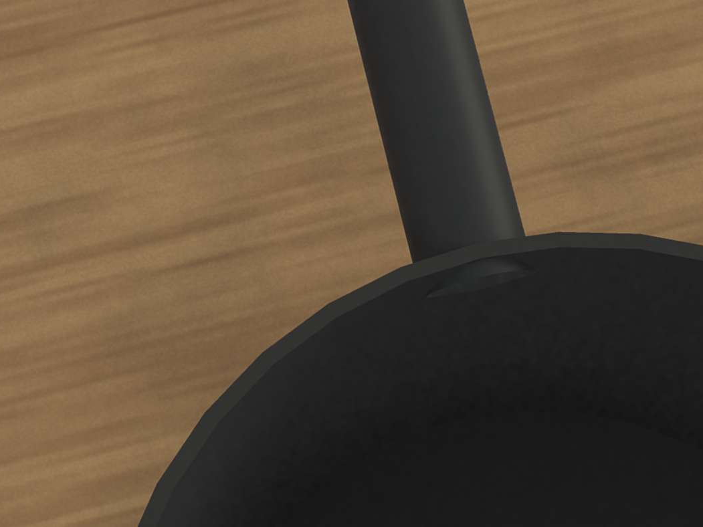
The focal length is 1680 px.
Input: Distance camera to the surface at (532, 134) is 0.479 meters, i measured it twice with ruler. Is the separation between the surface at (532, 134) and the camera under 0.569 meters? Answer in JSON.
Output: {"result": true}
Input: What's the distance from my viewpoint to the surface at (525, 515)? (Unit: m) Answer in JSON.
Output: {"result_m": 0.432}
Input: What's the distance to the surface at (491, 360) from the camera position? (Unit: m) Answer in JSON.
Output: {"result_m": 0.404}
